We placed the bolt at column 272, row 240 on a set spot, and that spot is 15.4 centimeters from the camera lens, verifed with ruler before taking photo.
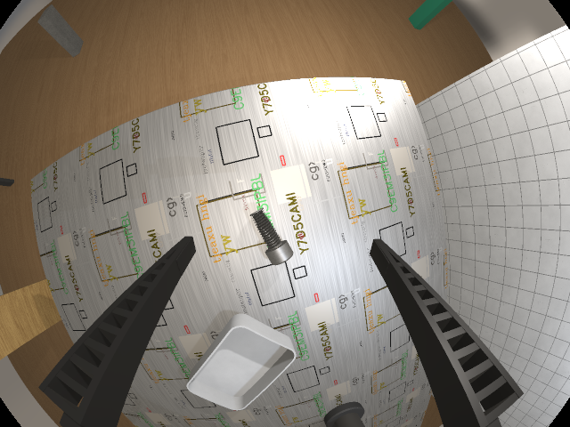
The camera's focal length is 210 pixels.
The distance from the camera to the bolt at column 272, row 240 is 15.4 centimeters.
